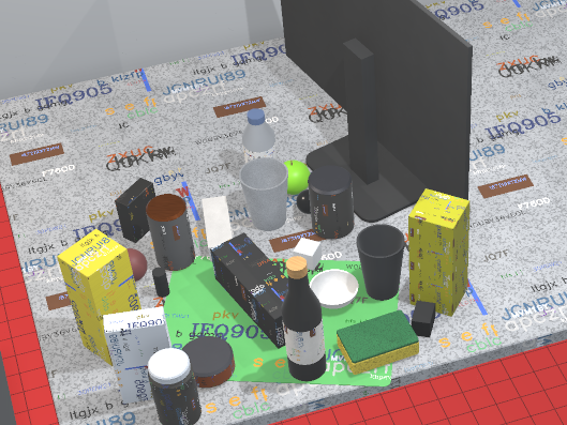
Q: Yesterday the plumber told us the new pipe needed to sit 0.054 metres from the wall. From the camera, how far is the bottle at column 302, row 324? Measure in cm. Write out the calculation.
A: Actual span ≈ 5.8 cm
Opposite edges: (283, 320), (321, 316)
Span in pixels = √((321 - 283)² + (320 - 316)²) = 38 px
Focal length ≈ 1340 px
Distance from the camera = focal length × actual span / span in pixels = 1340 × 5.8 / 38 = 204.5 cm
